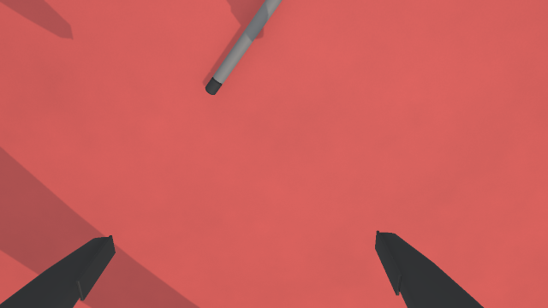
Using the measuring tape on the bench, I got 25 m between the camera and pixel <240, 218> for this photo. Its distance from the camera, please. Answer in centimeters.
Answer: That 25 m doesn't fit this picture. I'd estimate 25 cm.
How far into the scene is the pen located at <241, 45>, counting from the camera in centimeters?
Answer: 19.6 cm
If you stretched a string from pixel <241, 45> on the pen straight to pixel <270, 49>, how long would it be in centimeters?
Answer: 1.7 cm
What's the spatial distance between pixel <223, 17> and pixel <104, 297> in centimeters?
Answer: 22.9 cm
